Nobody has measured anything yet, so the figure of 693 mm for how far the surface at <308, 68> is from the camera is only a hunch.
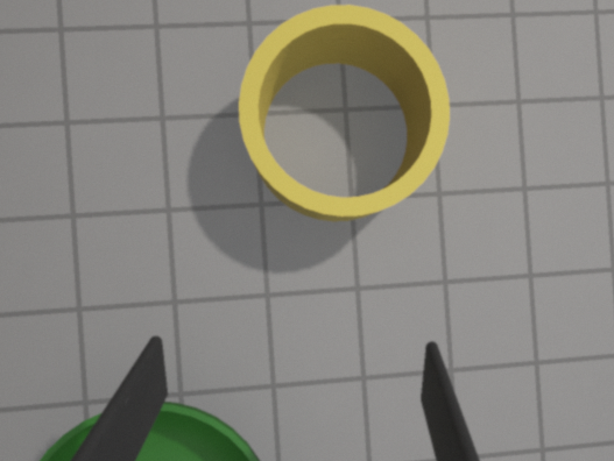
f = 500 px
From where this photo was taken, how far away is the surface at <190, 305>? 261 mm
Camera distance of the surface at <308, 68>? 266 mm
